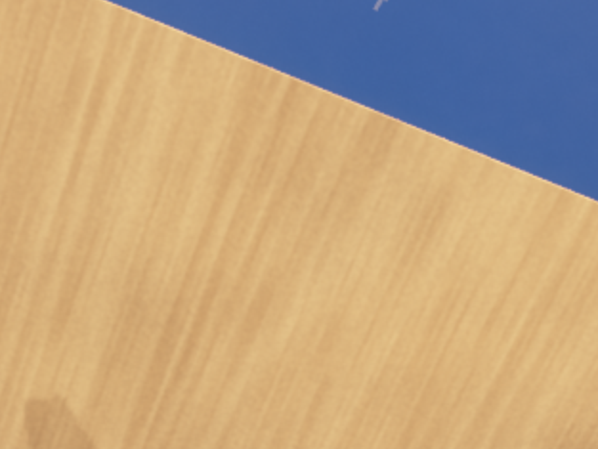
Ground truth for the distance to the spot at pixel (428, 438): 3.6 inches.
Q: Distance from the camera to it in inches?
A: 3.6 inches
